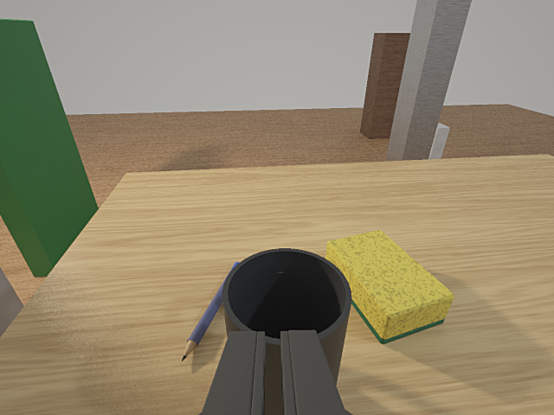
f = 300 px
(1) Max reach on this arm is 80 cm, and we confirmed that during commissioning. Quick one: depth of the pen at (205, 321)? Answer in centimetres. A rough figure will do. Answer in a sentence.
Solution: The pen at (205, 321) sits about 27 cm away.
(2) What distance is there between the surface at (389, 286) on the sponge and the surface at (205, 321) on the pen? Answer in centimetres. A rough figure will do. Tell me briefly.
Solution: 17 cm or so.
